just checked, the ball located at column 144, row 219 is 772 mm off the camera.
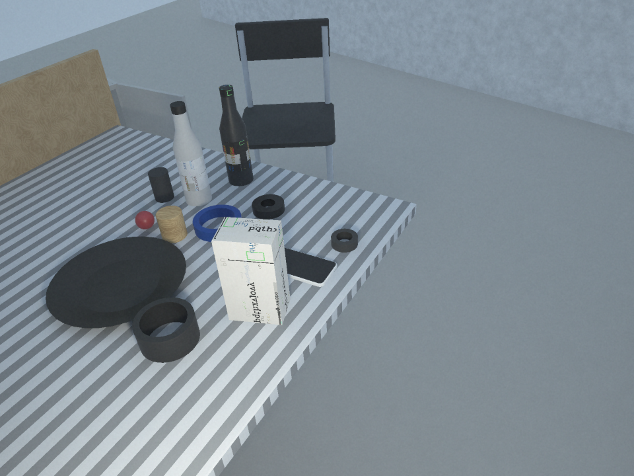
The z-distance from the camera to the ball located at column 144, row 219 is 772 mm.
